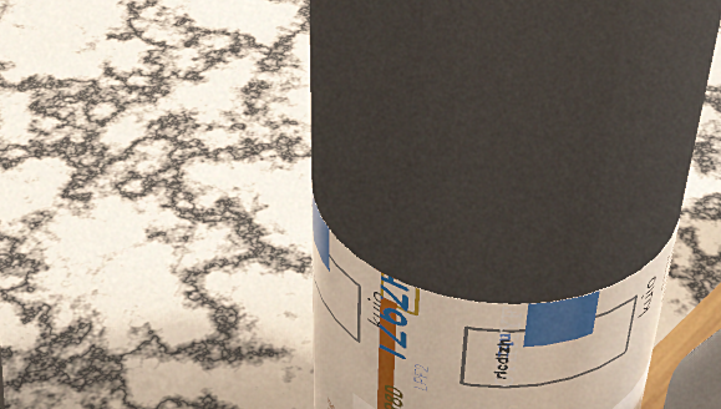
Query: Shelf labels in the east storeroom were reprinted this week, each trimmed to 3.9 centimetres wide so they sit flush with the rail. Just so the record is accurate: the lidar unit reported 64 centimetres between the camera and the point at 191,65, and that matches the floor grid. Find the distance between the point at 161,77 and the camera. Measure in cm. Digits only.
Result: 63.1
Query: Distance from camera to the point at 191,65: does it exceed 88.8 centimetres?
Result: no
